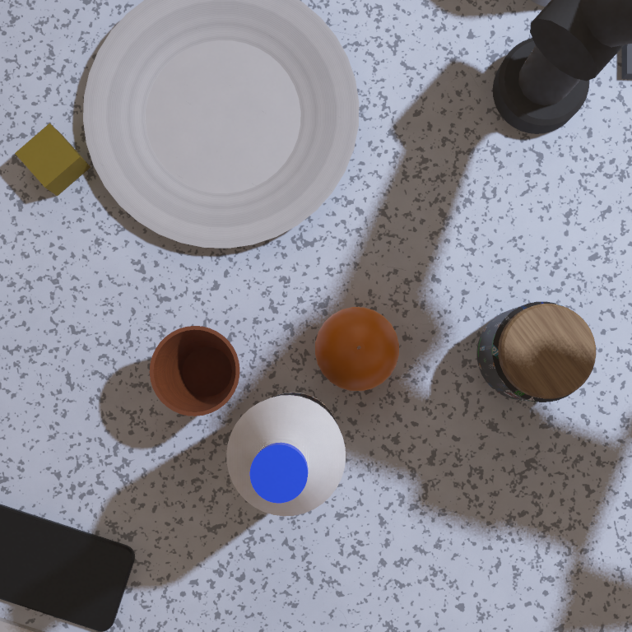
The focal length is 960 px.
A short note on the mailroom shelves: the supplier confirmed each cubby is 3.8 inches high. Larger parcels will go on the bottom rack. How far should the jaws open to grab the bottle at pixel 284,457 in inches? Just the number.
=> 2.9
